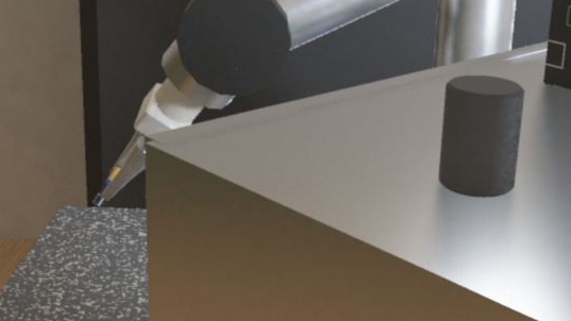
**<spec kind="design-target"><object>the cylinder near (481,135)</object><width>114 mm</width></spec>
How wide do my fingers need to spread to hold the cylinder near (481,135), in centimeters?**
In reality, the cylinder near (481,135) is 2.5cm wide.

